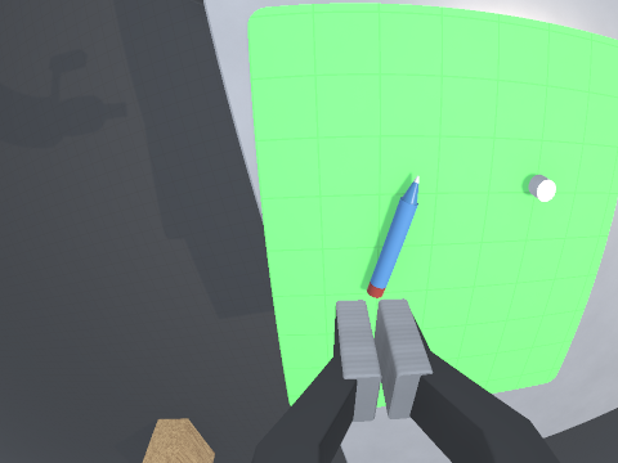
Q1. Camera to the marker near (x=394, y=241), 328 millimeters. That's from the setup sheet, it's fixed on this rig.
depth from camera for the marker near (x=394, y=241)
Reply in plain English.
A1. From what you told me, 328 millimeters.

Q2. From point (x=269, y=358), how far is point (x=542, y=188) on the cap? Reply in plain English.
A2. I get 1476 millimeters.

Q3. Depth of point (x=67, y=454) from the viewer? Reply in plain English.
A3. 2256 millimeters from the camera.

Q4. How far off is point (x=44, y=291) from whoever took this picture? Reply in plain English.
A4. Depth: 1504 millimeters.

